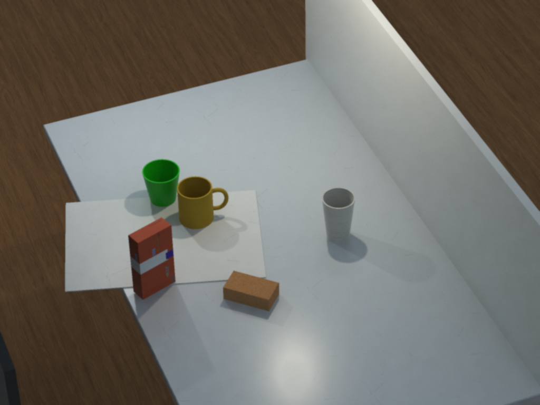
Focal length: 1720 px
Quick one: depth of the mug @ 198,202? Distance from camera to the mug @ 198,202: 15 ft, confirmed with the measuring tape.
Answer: The depth is 15 ft.
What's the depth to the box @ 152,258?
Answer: That's 14 ft.
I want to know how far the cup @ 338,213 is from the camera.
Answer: Depth: 15 ft.
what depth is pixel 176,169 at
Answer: That's 15 ft.
